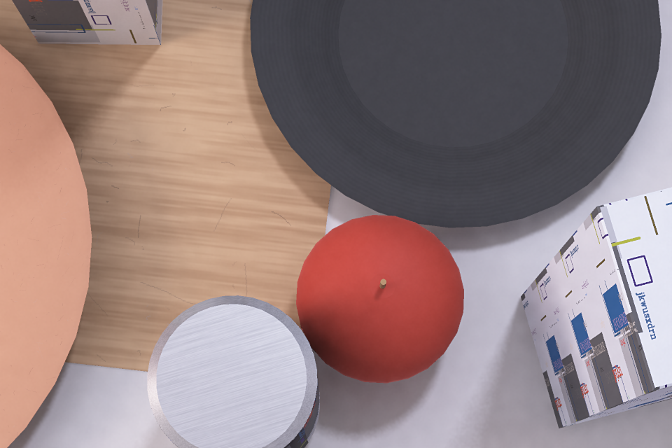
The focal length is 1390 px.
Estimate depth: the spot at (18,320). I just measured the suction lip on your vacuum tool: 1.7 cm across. About 65 cm.
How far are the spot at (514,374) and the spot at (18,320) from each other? Estimated: 23.5 cm.
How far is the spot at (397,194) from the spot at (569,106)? Just about 9.6 cm.
